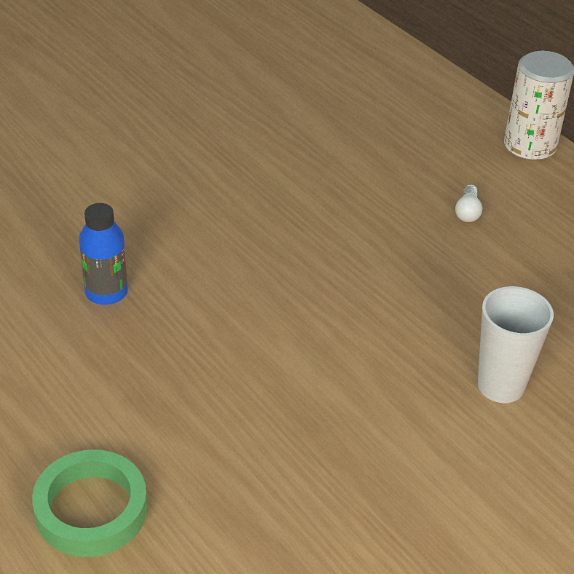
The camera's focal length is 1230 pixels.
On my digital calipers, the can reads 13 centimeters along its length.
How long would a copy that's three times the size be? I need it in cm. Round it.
39 centimeters
